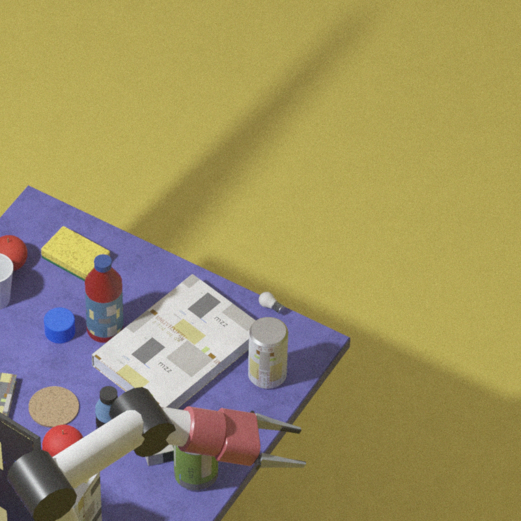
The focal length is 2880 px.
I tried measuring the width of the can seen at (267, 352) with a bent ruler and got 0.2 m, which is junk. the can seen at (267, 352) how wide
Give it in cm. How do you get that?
Distance ≈ 486.6 cm
Edge pixels: (249, 352), (287, 353)
Span in pixels = √((287 - 249)² + (353 - 352)²) = 38 px
True span = distance · span in pixels / focal length = 486.6 · 38 / 2880 = 6.4 cm
